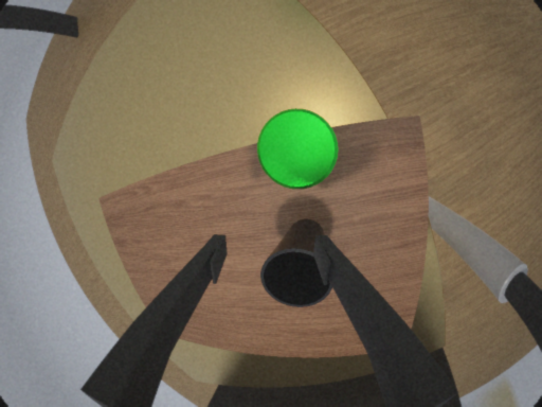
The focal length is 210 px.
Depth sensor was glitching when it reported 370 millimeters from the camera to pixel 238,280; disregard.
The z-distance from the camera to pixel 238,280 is 312 millimeters.
